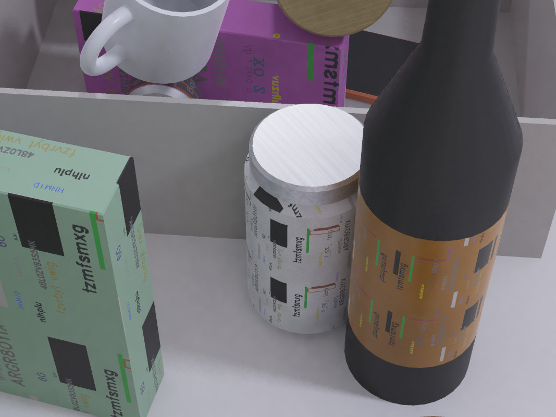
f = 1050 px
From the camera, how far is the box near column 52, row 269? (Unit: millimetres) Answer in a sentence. The range from the camera to the box near column 52, row 269 is 511 mm.
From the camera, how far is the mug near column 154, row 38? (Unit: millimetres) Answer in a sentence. The mug near column 154, row 38 has a depth from the camera of 632 mm.
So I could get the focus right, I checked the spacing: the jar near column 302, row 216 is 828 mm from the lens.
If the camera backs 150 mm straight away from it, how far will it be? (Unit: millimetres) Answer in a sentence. That comes to 978 mm.
